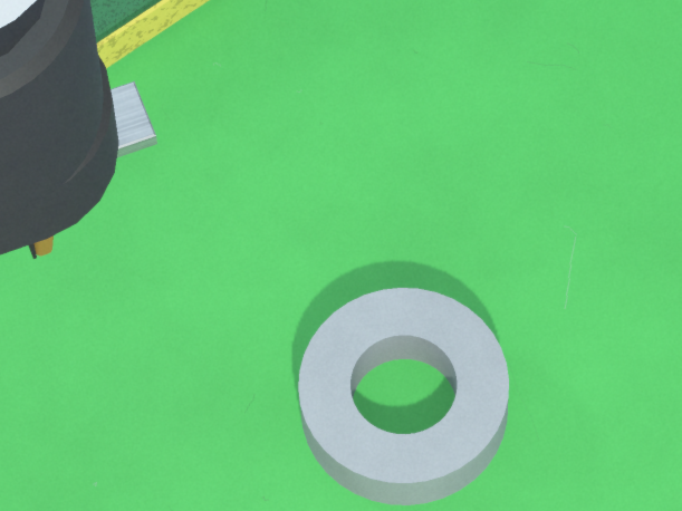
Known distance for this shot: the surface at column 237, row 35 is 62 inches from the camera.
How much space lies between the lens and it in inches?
62 inches
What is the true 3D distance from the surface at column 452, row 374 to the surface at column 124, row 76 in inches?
7.9 inches
